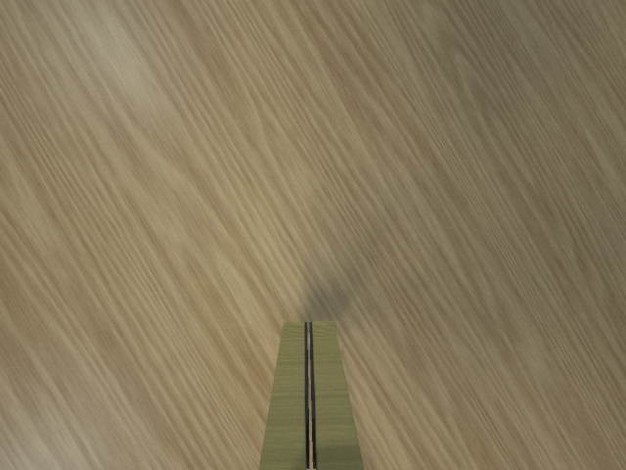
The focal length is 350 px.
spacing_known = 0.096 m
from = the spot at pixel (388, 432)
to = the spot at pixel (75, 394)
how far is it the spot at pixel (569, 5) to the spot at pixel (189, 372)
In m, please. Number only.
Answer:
0.206
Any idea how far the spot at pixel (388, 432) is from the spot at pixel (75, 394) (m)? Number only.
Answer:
0.096
